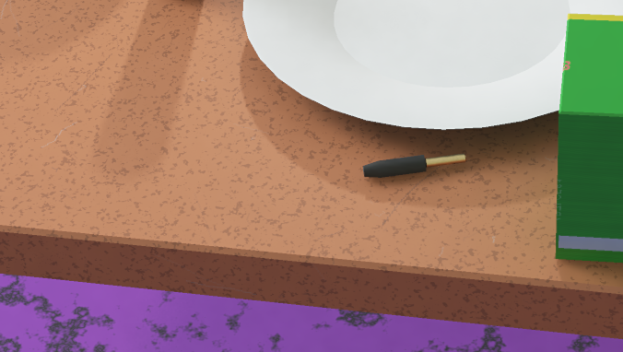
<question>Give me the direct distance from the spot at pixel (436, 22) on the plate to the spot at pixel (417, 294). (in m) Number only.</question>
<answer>0.162</answer>
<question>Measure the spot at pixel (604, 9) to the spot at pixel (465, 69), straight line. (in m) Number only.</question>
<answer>0.073</answer>
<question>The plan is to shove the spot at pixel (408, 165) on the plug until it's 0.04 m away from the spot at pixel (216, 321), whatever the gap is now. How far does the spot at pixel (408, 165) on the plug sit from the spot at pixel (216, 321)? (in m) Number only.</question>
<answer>1.032</answer>
